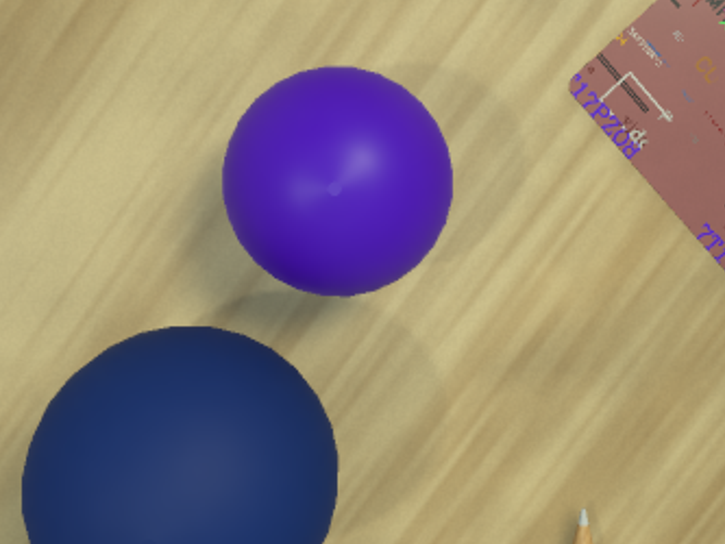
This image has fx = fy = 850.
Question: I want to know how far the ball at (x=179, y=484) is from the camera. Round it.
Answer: 16 cm

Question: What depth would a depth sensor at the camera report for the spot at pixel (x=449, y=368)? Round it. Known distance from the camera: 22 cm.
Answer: 22 cm

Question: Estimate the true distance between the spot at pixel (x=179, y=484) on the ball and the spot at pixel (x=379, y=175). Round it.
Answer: 7 cm

